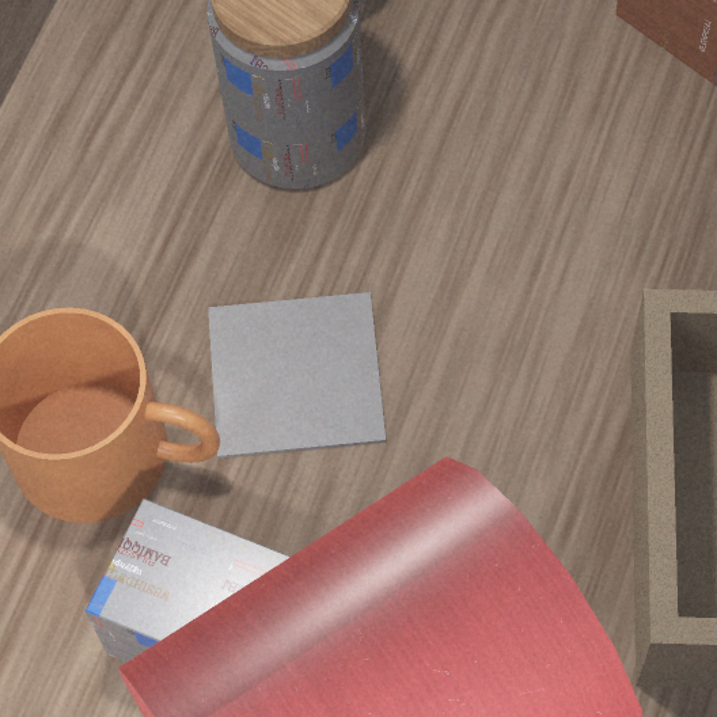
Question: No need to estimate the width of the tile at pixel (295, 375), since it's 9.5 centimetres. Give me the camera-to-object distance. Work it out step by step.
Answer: True size ≈ 9.5 cm, as given
Edge pixels: (213, 382), (378, 367)
Size in the image = √((378 − 213)² + (382 − 367)²) = 166 px
Focal length ≈ 1880 px
Depth = focal length × true size ÷ size in the image = 1880 × 9.5 ÷ 166 = 107.6 cm
